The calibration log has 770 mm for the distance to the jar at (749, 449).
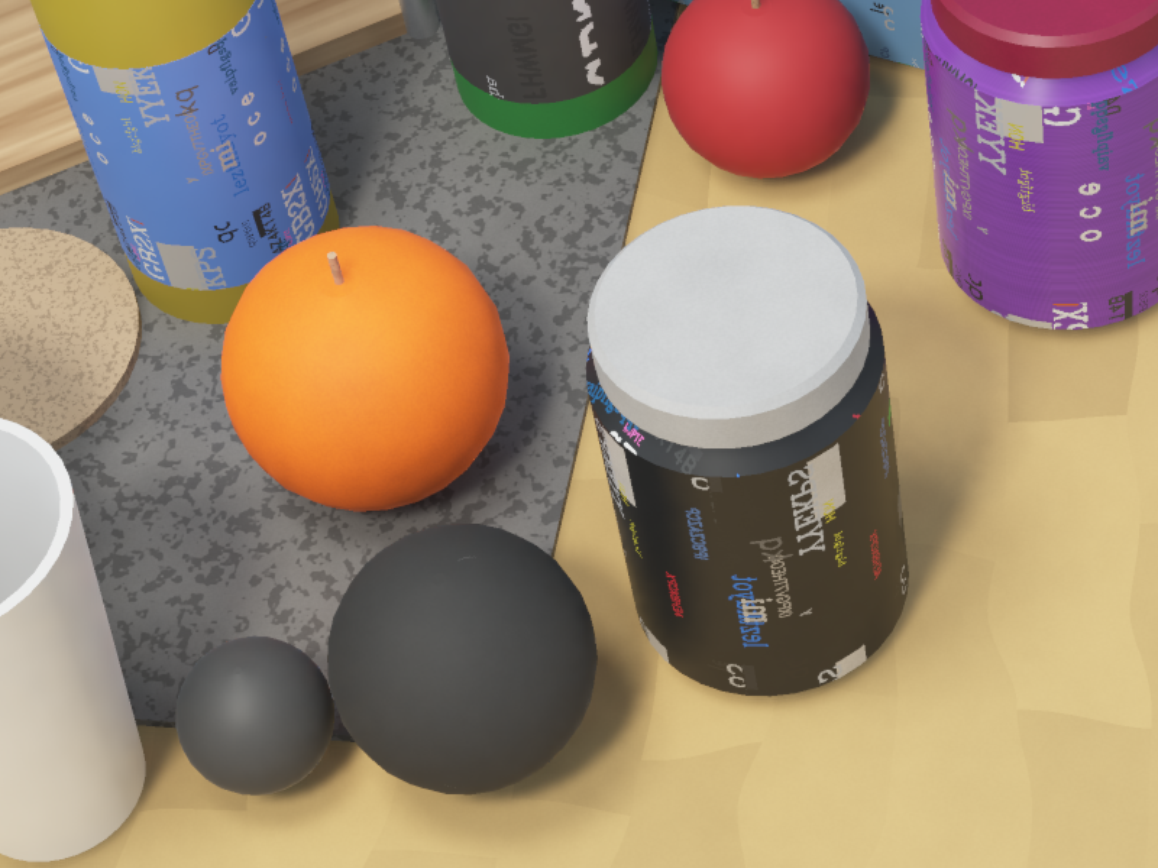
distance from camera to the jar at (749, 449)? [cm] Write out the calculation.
Distance = 77.0 cm (from the question)
So the depth is 77.0 cm.
